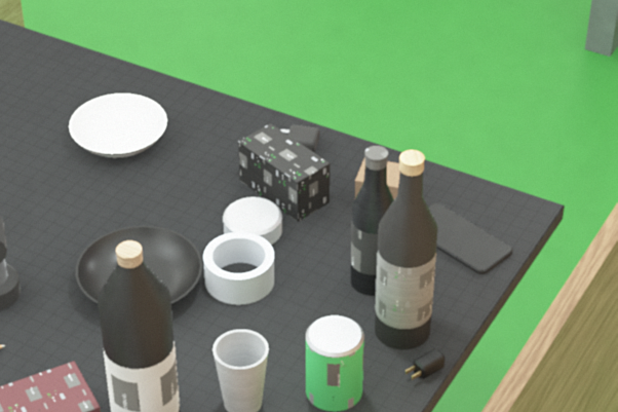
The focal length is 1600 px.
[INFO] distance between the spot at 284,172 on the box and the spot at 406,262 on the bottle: 0.34 m.
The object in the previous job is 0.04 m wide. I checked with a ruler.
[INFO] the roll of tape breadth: 0.1 m.
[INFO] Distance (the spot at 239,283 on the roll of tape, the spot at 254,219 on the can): 0.14 m.
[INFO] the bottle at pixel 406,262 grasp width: 0.07 m.
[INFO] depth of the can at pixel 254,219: 2.32 m.
